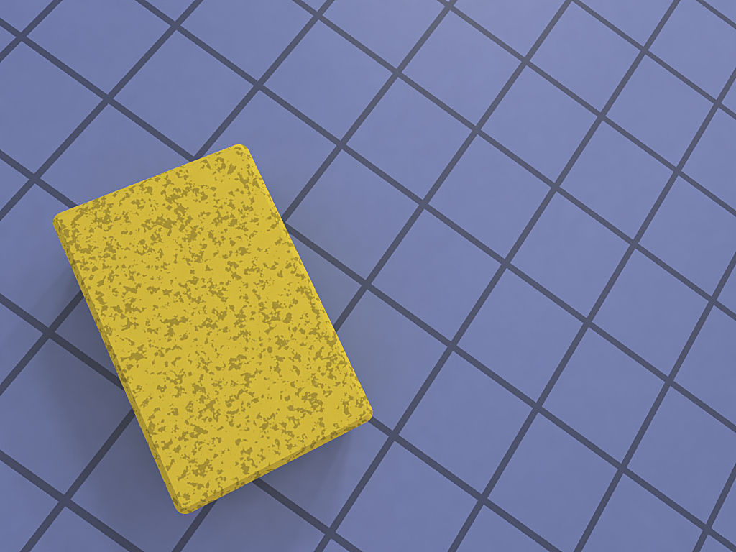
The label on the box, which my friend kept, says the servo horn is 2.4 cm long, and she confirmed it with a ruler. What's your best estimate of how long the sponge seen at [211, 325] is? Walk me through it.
Distance from the camera ~ 20.0 cm
Edge pixels: (151, 177), (277, 467)
Span in pixels = sqrt((277 - 151)**2 + (467 - 177)**2) = 316 px
Focal length ~ 640 px
Physical span = distance from the camera * span in pixels / focal length = 20.0 * 316 / 640 = 9.9 cm
